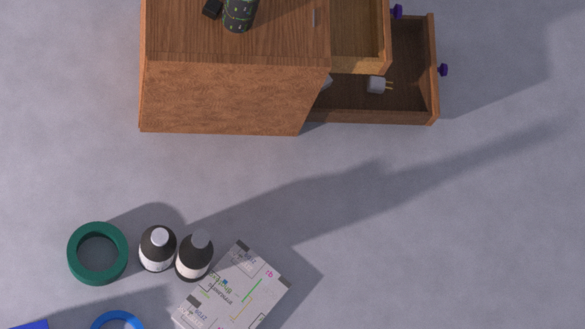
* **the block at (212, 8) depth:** 187 cm
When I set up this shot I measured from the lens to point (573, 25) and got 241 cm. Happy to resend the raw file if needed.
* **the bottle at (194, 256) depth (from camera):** 196 cm
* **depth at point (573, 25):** 241 cm
